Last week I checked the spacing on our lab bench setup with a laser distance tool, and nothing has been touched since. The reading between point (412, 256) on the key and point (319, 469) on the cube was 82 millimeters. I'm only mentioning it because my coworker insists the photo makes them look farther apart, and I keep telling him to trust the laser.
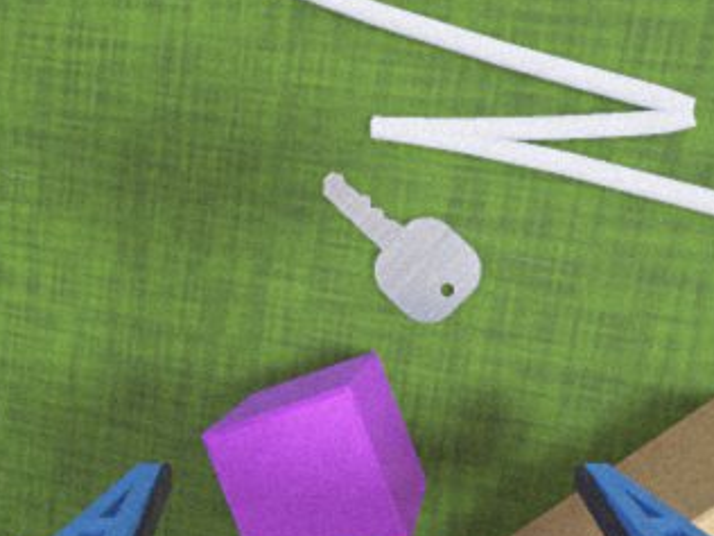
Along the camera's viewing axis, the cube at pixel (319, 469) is 229 millimeters out.
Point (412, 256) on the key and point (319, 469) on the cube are 82 millimeters apart.
